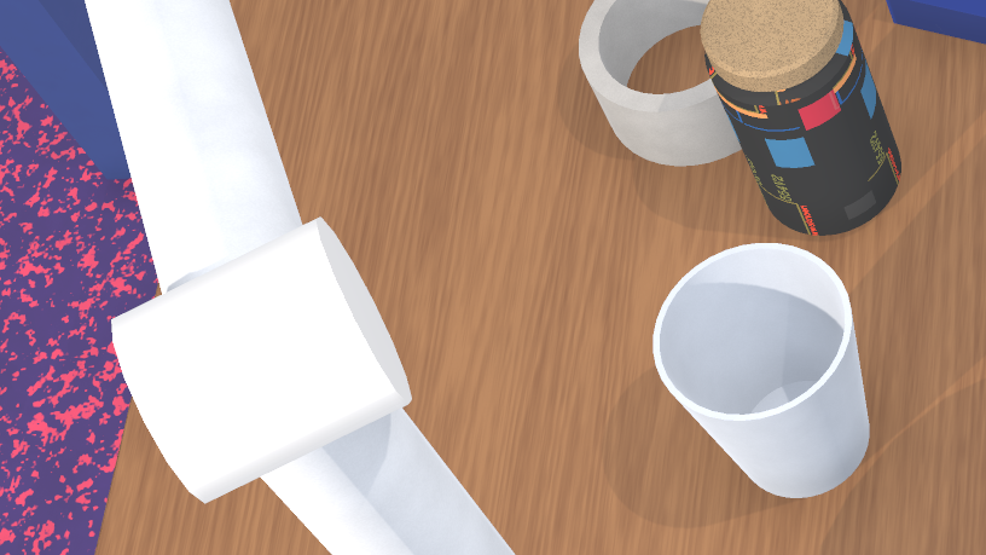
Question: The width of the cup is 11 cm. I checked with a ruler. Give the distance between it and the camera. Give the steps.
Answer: Actual span = 11.0 cm, as given
Edge pixels: (667, 387), (858, 358)
Span in pixels = √((858 - 667)² + (387 - 358)²) = 193 px
Focal length ≈ 2780 px
Distance = focal length · actual span / span in pixels = 2780 · 11.0 / 193 = 158.4 cm
